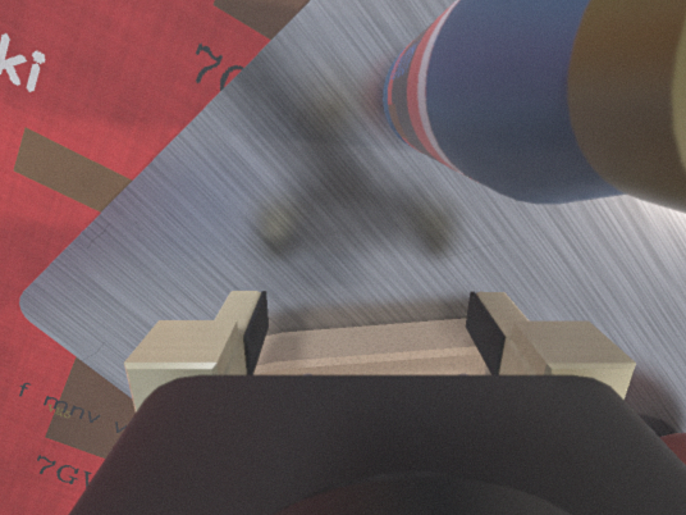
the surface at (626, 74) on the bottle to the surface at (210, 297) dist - 16.8 cm
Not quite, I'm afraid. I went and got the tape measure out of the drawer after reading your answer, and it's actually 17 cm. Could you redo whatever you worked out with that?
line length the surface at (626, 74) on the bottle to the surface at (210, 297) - 17 cm
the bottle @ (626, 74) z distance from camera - 3 cm
